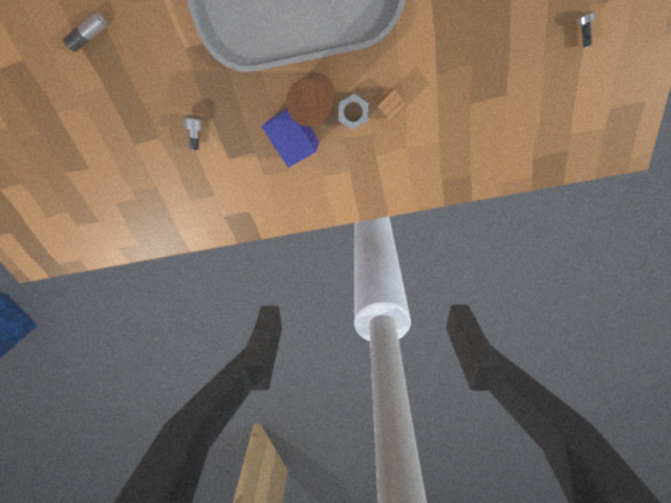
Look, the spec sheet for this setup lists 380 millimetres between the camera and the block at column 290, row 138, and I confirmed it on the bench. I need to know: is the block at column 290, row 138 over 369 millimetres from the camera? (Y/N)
Y
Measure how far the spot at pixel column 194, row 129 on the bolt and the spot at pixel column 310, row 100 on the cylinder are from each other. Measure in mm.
172
